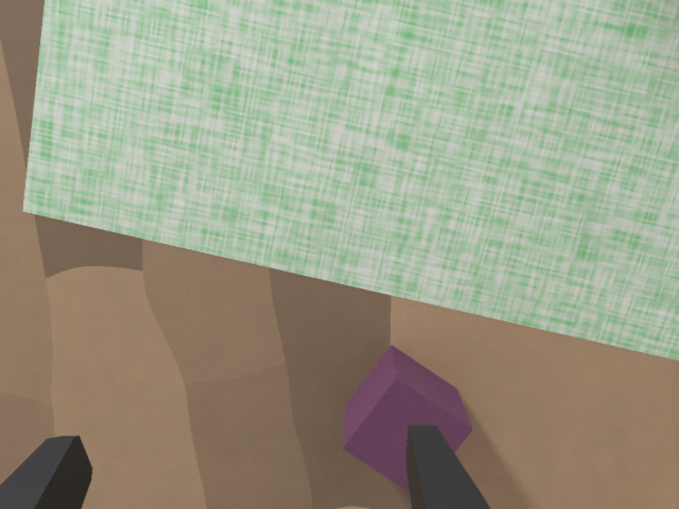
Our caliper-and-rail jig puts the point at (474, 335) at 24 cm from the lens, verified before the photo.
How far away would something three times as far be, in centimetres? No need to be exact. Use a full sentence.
Going by the figure you gave, it's 72 cm.
